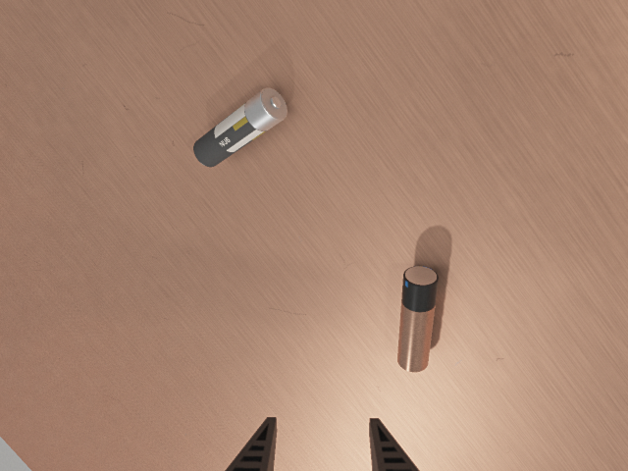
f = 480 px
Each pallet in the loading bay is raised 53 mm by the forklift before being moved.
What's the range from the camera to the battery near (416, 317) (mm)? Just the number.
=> 203
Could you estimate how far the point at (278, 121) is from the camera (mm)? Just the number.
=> 195
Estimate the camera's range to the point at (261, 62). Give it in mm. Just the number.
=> 197
